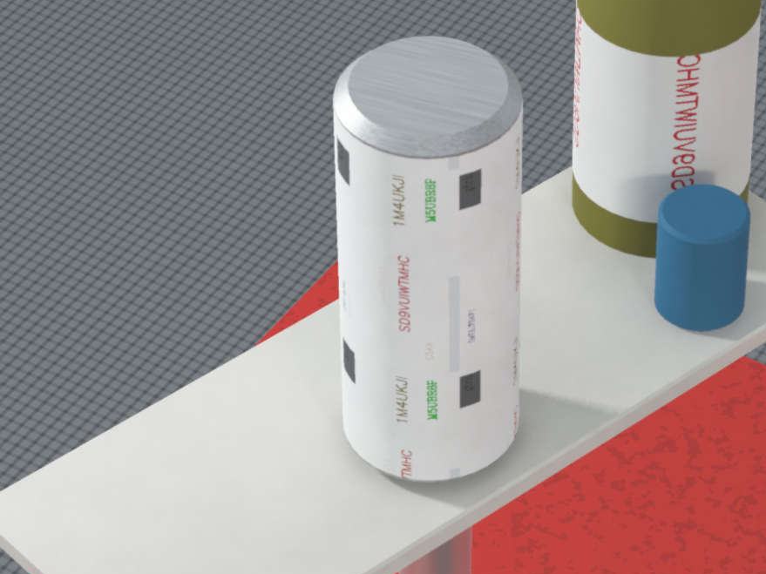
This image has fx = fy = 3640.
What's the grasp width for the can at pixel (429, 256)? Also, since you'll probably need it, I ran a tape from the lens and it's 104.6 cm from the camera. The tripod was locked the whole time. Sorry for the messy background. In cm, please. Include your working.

Depth ≈ 104.6 cm (as stated)
Edges: (338, 259), (520, 259)
Size in pixels = 520 - 338 = 182 px
Physical size = depth · size in pixels / focal length = 104.6 · 182 / 3640 = 5.2 cm
